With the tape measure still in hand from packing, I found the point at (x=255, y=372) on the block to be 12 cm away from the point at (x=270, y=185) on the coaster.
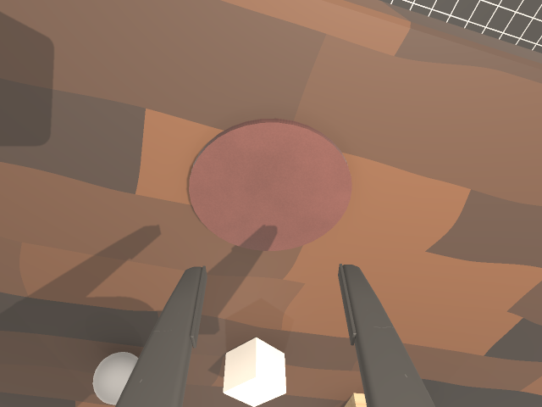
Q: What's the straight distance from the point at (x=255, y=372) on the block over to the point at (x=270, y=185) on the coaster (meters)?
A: 0.12
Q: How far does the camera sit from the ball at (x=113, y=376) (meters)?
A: 0.23
